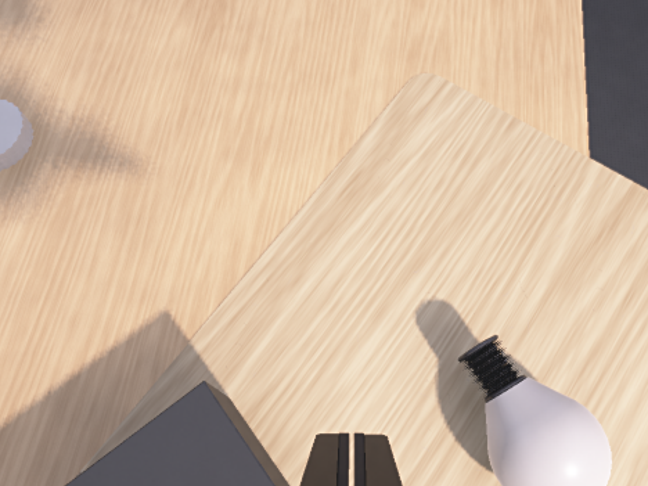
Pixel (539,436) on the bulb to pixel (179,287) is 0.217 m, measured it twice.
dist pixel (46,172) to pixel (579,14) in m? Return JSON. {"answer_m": 0.407}
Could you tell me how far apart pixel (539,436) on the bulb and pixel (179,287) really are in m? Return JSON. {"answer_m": 0.217}
